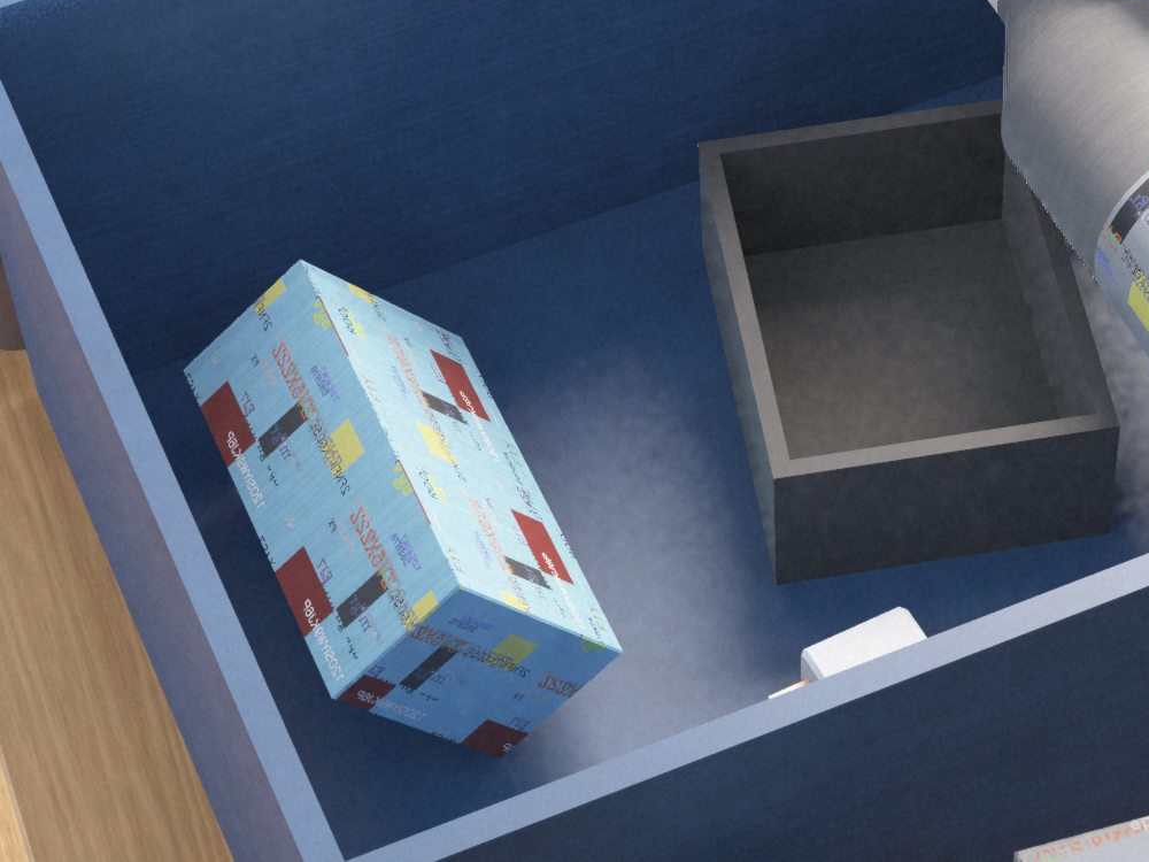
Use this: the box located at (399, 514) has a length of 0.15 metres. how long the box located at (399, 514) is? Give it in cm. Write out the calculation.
True span = 15.0 cm (as stated)
So the length is 15.0 cm.
